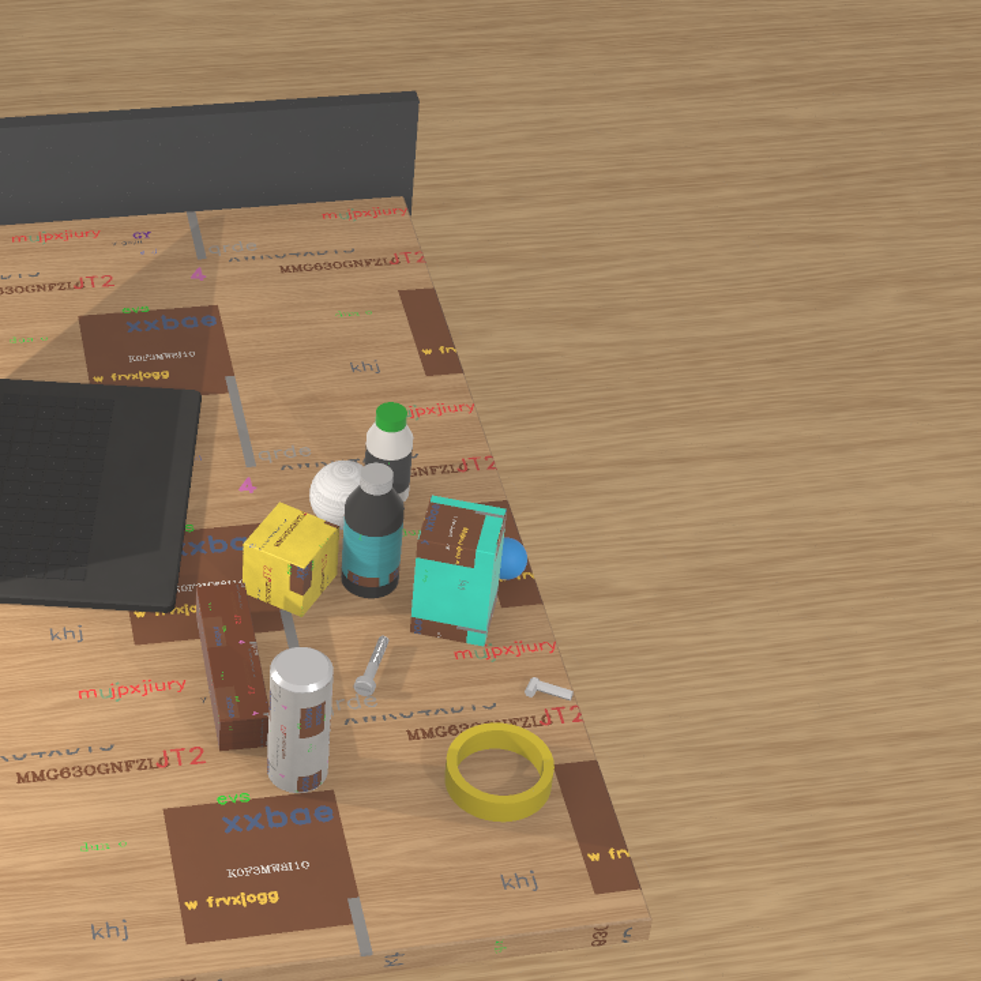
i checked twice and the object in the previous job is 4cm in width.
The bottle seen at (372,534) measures 5cm across.
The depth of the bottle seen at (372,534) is 232cm.
